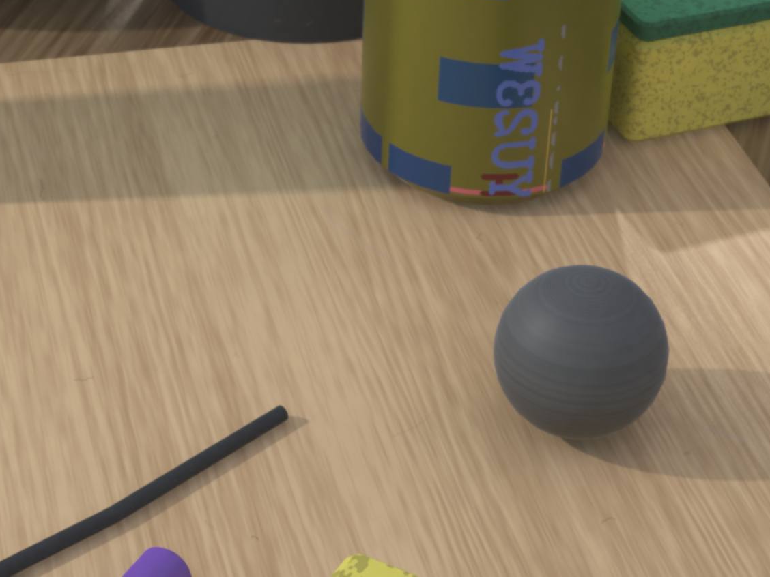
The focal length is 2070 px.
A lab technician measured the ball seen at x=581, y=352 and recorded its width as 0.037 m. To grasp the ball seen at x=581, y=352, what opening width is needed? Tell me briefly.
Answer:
0.037 m wide.
